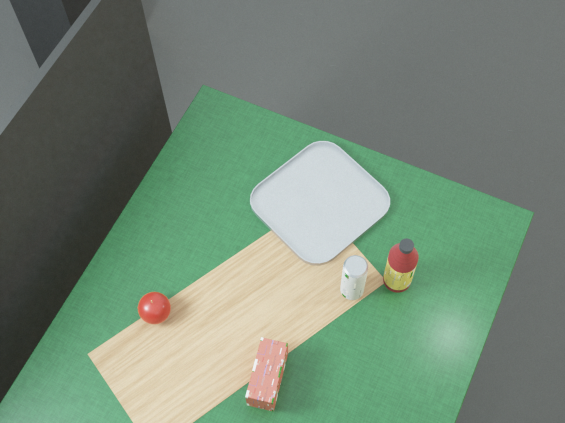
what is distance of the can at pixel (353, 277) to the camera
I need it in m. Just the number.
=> 1.75
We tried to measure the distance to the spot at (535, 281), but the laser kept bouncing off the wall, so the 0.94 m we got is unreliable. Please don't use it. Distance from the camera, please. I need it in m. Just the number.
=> 2.85
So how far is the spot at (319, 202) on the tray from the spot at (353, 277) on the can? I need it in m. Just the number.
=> 0.29
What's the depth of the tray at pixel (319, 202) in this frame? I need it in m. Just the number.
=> 1.98
